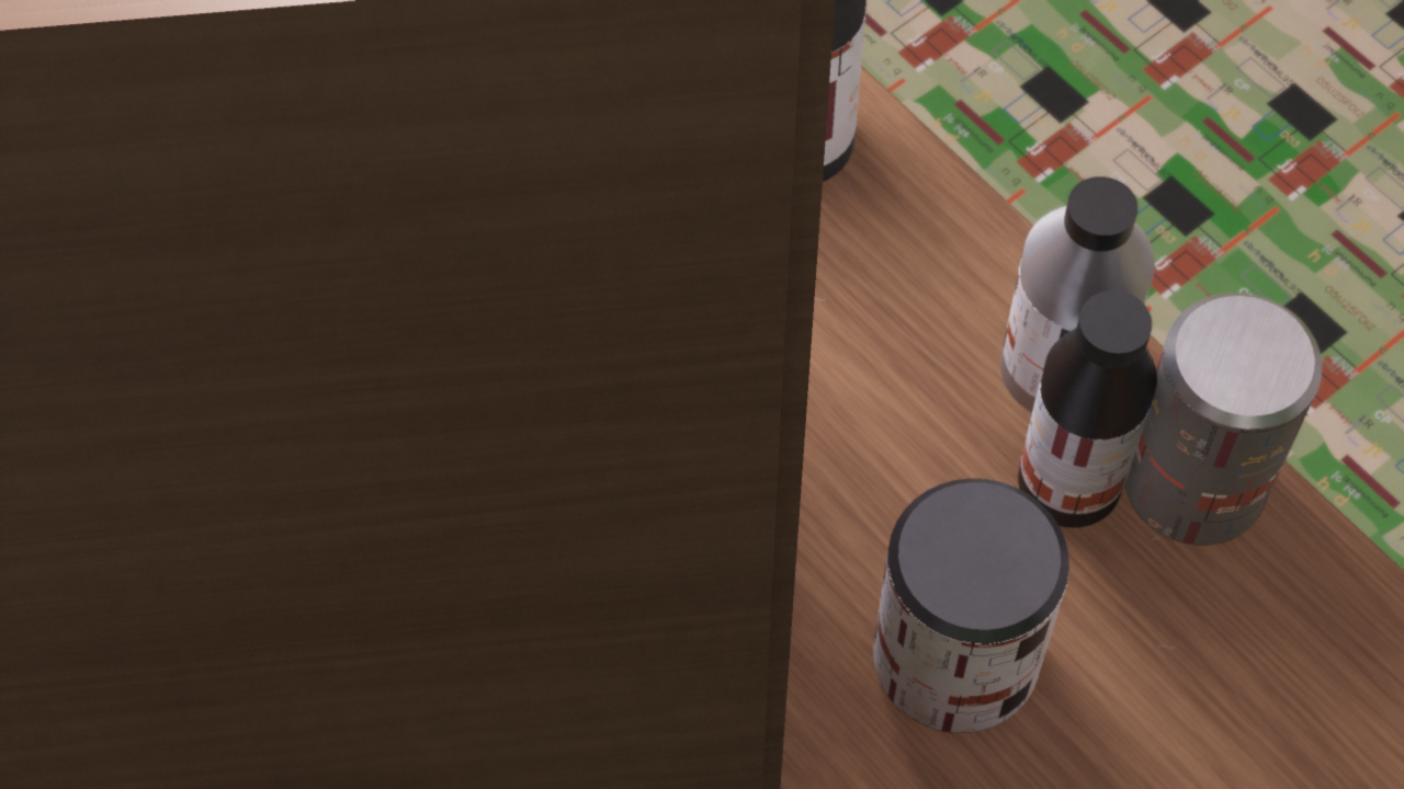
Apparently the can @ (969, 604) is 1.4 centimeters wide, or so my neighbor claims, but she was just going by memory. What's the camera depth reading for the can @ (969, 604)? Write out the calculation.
Actual span ≈ 7.1 cm
Endpoints: (882, 588), (1054, 623)
Apparent span = √((1054 - 882)² + (623 - 588)²) = 176 px
Focal length ≈ 2400 px
Distance from the camera = focal length · actual span / apparent span = 2400 · 7.1 / 176 = 96.8 cm
